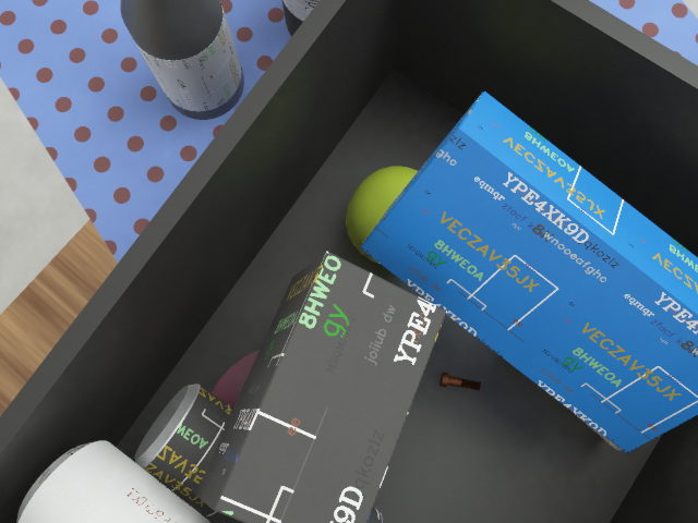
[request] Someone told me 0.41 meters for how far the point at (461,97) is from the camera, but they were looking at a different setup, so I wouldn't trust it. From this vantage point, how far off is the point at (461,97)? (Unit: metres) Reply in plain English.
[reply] The distance from the camera to the point at (461,97) is 0.507 meters.
